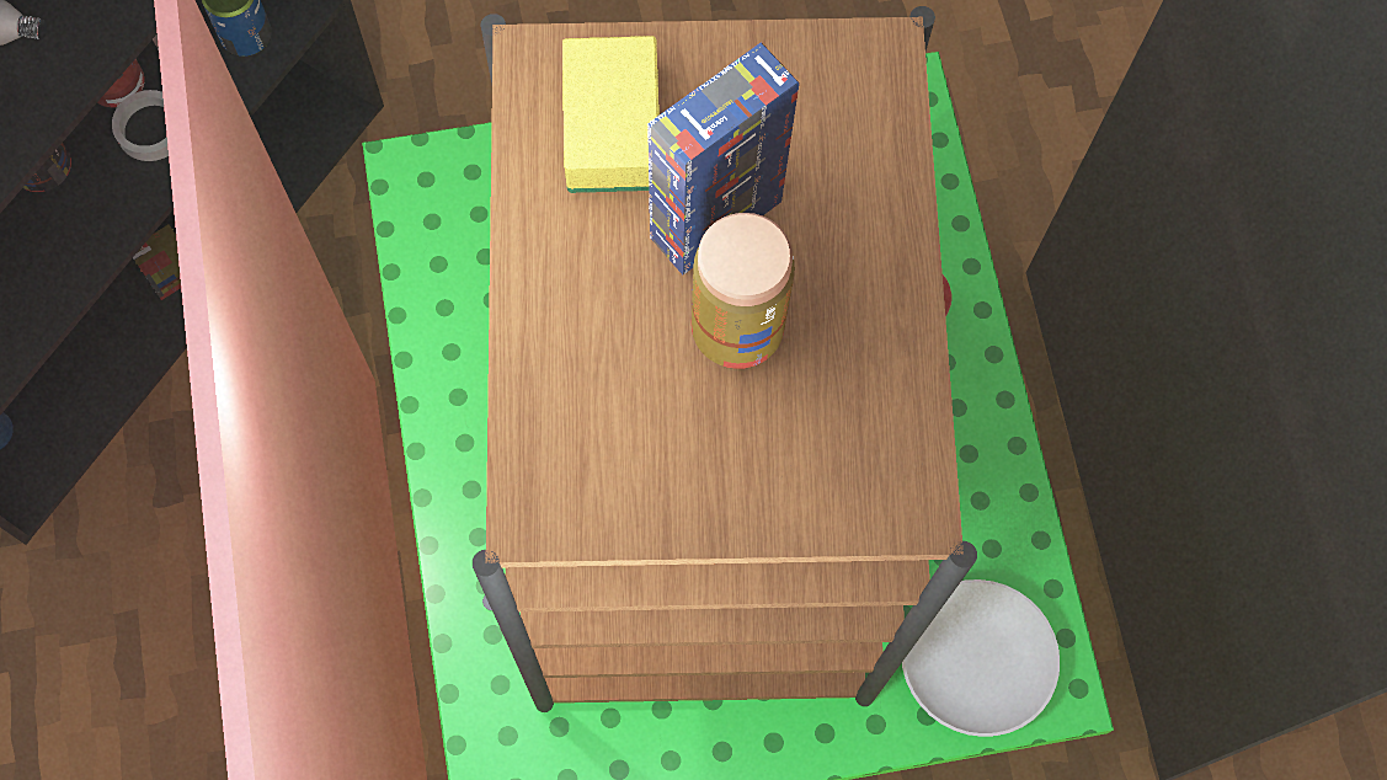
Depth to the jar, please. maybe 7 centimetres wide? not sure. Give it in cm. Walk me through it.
Actual size ≈ 6.1 cm
Opposite edges: (693, 283), (789, 297)
Apparent size = √((789 - 693)² + (297 - 283)²) = 97 px
Focal length ≈ 1700 px
Depth = focal length × actual size / apparent size = 1700 × 6.1 / 97 = 106.9 cm
